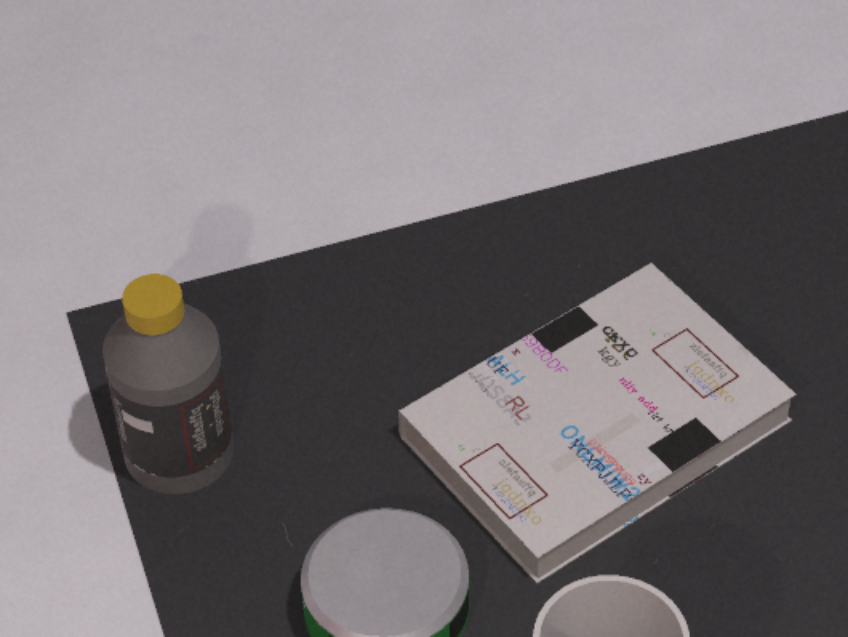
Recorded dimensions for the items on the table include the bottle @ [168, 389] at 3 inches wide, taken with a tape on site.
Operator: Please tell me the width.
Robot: 3 inches
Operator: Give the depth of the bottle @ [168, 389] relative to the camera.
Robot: roughly 58.3 inches
